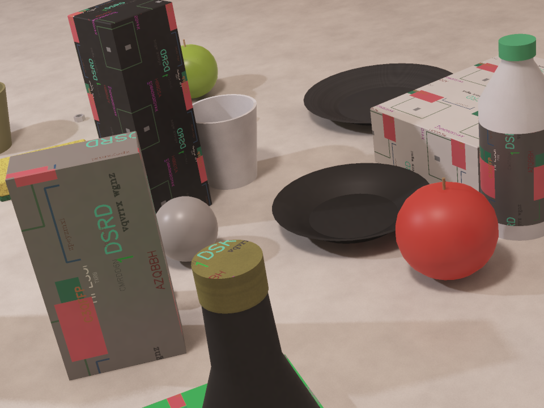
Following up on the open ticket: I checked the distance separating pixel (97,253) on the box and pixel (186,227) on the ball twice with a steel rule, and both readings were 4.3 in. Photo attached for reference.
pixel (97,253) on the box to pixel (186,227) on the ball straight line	4.3 in.
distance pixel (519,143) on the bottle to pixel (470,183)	3.1 in.
